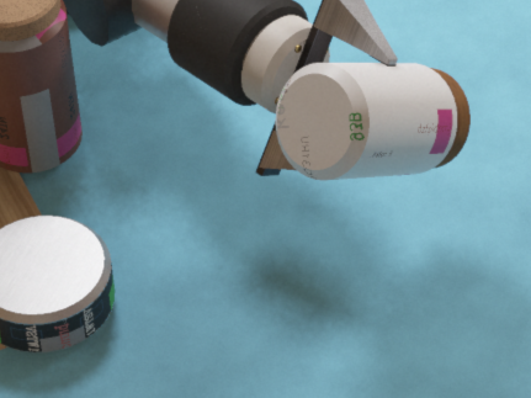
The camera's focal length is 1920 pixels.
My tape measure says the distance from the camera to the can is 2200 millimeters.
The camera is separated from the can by 2200 millimeters.
